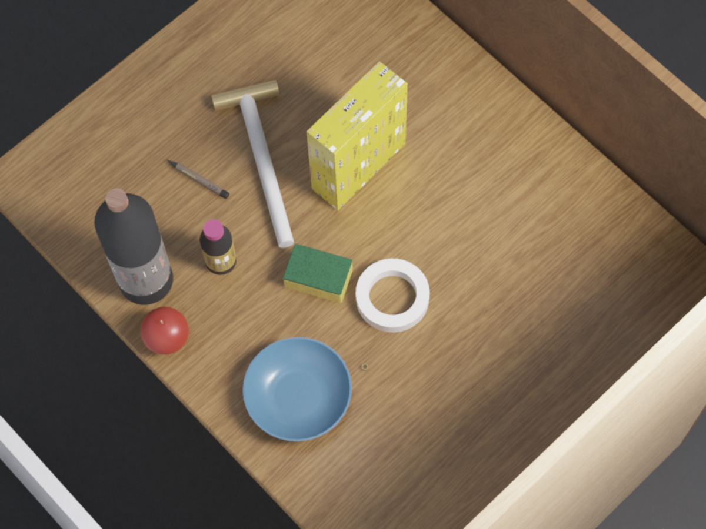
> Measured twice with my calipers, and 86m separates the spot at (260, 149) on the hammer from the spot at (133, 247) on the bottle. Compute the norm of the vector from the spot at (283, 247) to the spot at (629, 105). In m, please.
Close to 0.59m.
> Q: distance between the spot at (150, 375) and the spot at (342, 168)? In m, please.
That's roughly 1.06m.
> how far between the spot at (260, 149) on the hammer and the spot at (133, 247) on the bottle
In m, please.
It looks closer to 0.37m, so I'd double-check that 86m.
